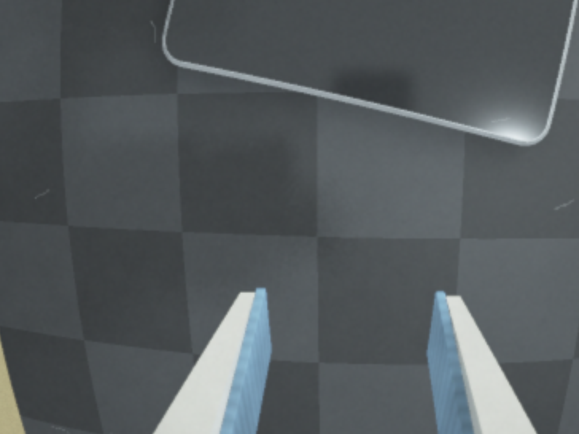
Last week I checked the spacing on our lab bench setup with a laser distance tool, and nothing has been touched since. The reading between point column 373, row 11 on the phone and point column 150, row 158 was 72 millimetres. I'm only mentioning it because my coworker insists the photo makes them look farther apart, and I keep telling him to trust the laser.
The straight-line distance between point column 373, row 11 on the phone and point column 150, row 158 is 72 millimetres.
